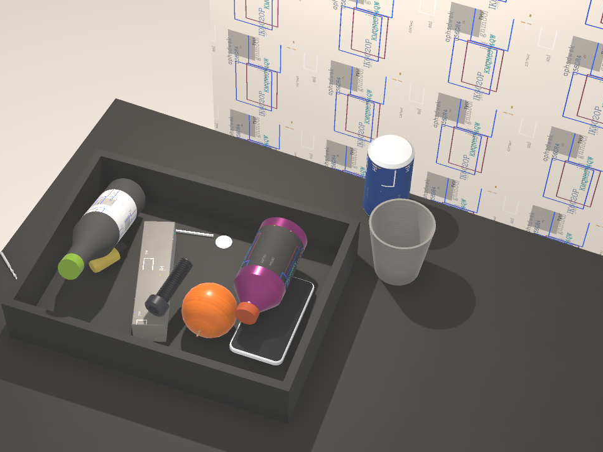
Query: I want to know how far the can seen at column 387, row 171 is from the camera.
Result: About 1.83 m from the camera.
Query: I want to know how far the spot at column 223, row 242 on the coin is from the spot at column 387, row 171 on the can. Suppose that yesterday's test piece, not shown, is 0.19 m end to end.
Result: My estimate is 0.26 m.
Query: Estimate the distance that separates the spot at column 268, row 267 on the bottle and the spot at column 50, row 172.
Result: Around 1.19 m.
